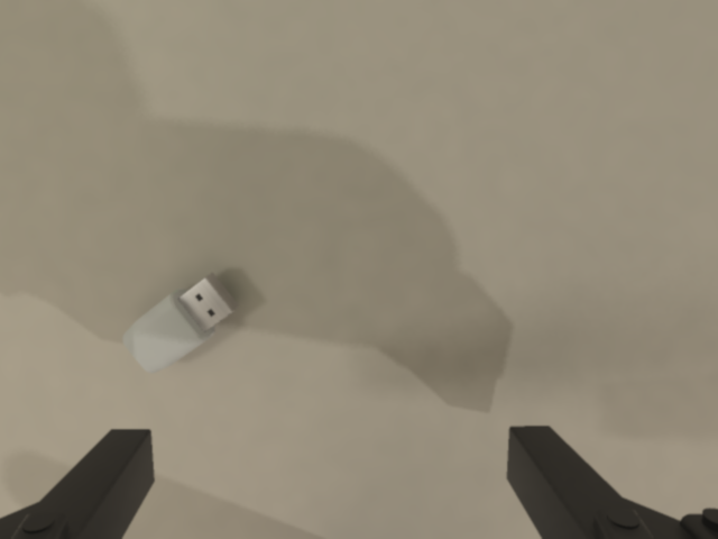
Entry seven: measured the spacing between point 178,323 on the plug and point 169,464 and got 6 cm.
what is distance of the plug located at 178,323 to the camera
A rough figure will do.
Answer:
14 cm
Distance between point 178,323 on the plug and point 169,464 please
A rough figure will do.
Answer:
6 cm
